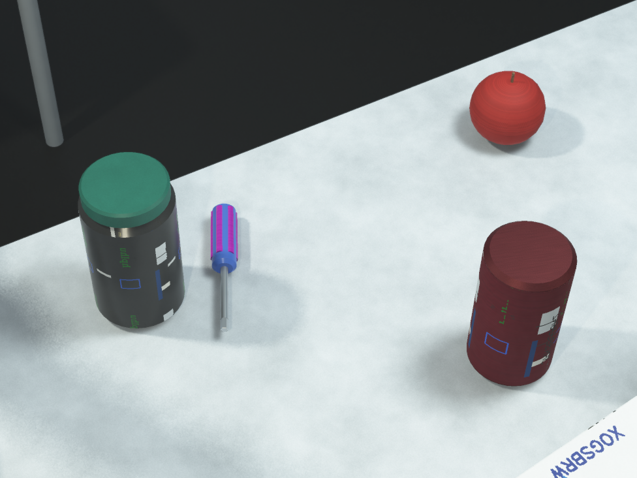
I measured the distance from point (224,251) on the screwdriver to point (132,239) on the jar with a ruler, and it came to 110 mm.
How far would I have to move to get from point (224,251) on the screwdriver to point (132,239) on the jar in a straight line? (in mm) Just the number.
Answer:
110
